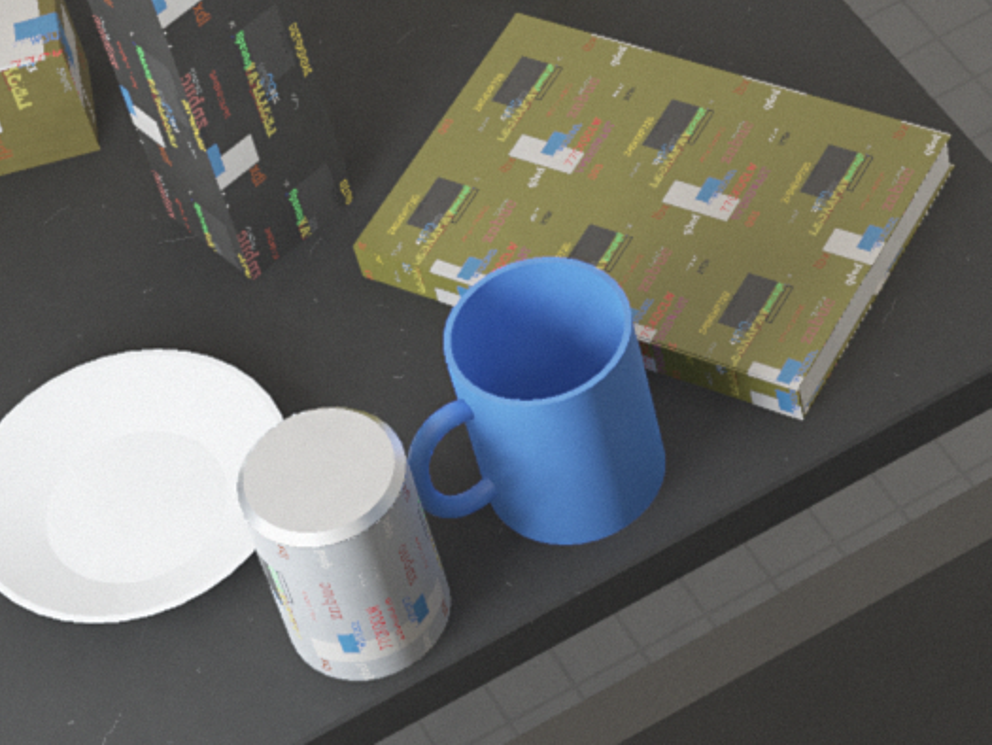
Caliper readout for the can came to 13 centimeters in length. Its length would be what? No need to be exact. 13 centimeters
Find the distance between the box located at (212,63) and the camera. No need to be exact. 173 centimeters
